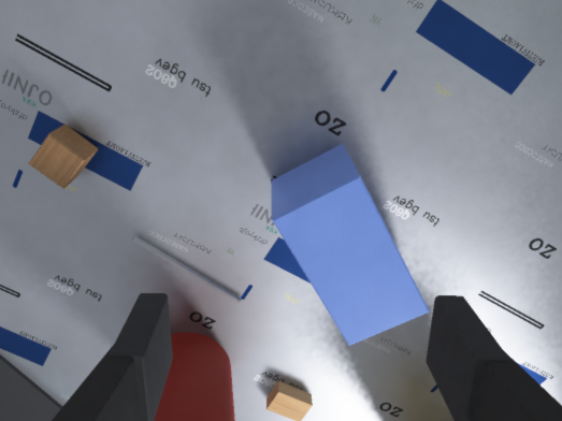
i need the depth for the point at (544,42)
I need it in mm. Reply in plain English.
I'd estimate 249 mm.
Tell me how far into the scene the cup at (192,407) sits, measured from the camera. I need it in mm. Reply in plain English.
Estimated at 253 mm.
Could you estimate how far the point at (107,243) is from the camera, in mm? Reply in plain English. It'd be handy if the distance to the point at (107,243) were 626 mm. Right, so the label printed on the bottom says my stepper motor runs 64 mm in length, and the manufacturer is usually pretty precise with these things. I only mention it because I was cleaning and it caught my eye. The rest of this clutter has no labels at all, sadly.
Its depth is about 291 mm.
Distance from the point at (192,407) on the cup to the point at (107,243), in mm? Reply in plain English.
My estimate is 113 mm.
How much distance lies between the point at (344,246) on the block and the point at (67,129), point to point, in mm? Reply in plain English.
Roughly 165 mm.
